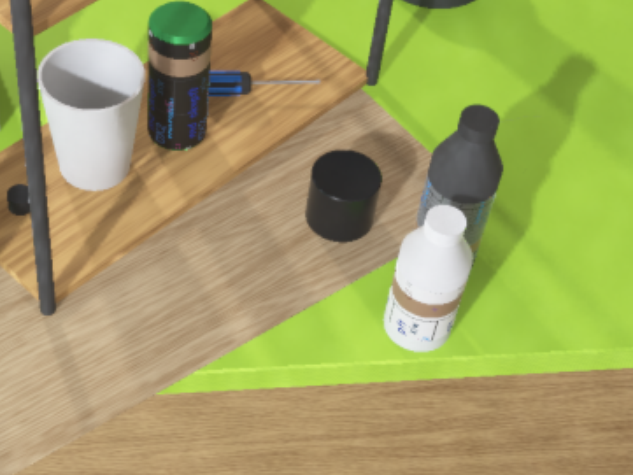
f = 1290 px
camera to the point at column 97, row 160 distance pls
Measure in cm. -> 107.2
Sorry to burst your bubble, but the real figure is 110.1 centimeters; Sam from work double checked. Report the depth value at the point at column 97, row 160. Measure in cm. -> 110.1
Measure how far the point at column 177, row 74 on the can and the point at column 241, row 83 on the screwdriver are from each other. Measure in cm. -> 12.6
